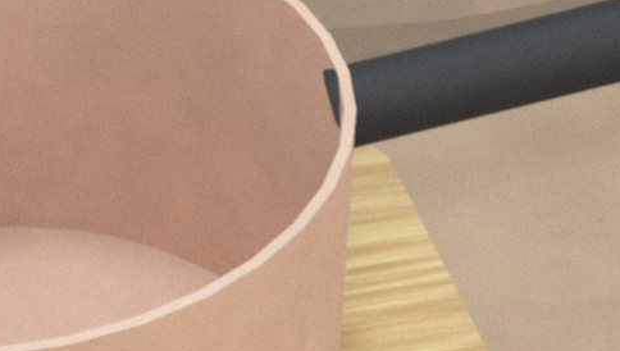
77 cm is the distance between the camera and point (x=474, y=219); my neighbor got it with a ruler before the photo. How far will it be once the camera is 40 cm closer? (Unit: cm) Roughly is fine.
37 cm
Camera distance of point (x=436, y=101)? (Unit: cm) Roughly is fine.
63 cm
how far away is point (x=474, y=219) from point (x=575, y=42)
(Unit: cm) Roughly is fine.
15 cm
